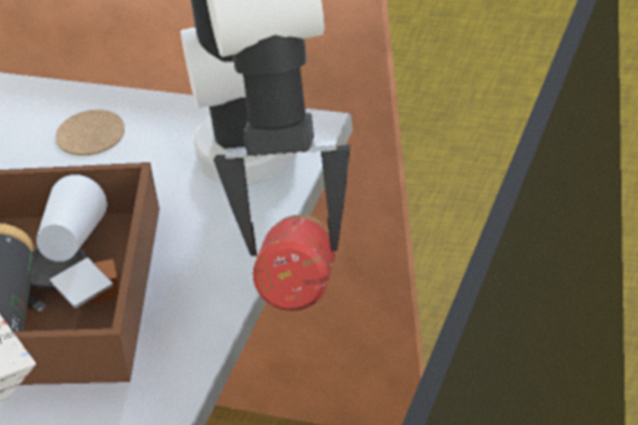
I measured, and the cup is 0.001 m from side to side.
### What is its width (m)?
Roughly 0.06 m. The 0.001 m figure must have the wrong number or unit.

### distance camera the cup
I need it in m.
2.46 m from the camera.

